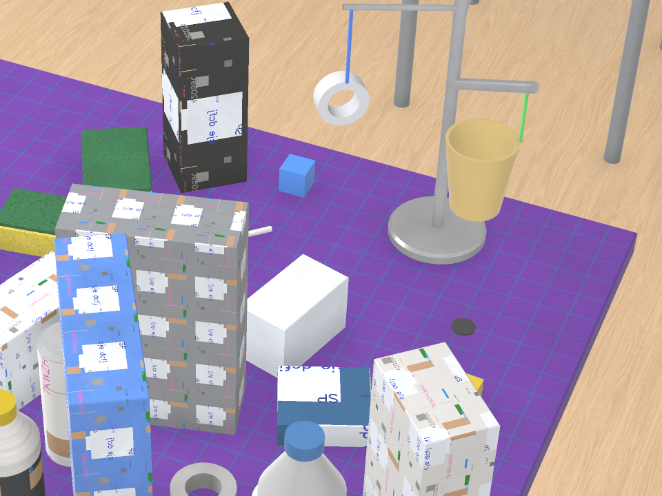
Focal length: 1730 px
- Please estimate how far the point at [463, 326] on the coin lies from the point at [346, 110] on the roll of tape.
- 0.24 metres
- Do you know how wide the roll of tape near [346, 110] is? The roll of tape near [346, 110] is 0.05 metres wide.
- 0.05 metres
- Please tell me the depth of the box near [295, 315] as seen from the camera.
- 1.62 metres
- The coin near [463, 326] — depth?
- 1.7 metres
